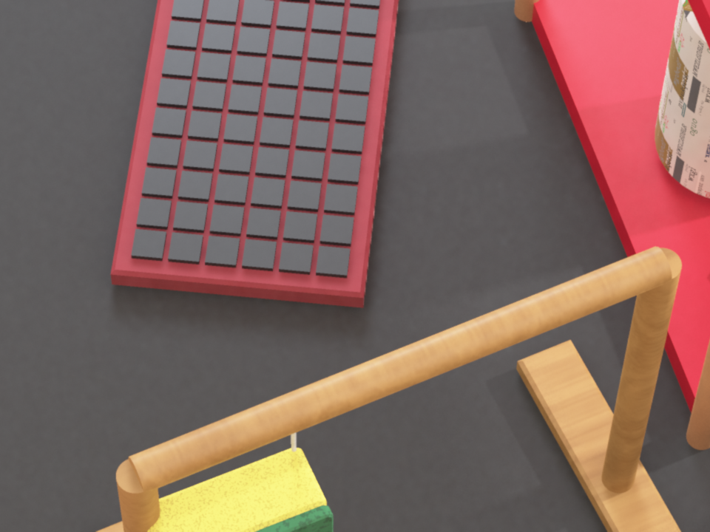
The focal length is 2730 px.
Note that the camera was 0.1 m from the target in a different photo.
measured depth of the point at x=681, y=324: 1.38 m.
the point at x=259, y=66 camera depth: 1.46 m.
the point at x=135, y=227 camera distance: 1.41 m.
